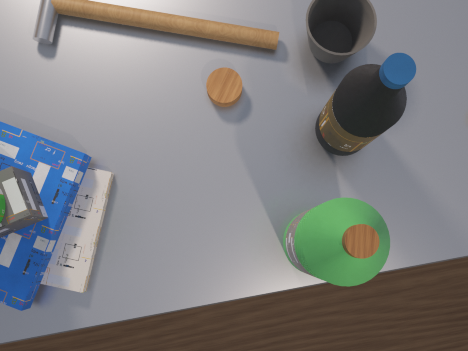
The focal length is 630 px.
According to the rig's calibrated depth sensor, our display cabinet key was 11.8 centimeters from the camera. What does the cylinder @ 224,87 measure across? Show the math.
Distance from the camera ≈ 85.3 cm
Edge pixels: (206, 87), (241, 87)
Apparent span = 241 - 206 = 35 px
Real span = distance from the camera × apparent span / focal length = 85.3 × 35 / 630 = 4.7 cm
